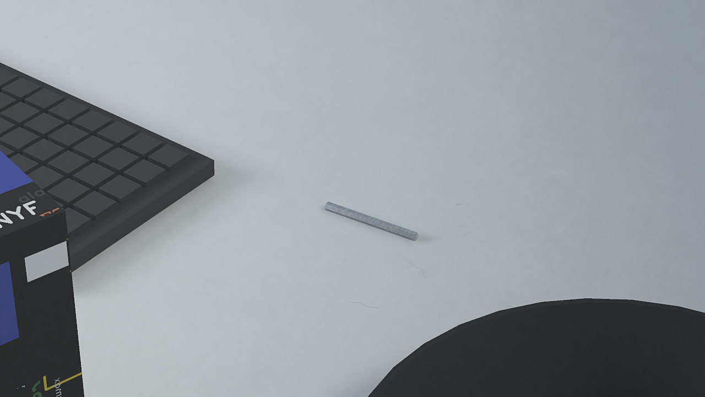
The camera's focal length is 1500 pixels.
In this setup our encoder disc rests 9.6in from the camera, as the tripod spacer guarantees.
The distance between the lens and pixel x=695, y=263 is 30.7in.
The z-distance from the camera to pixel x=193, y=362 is 27.8in.
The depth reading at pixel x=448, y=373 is 25.9in.
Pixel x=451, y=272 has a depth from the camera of 30.3in.
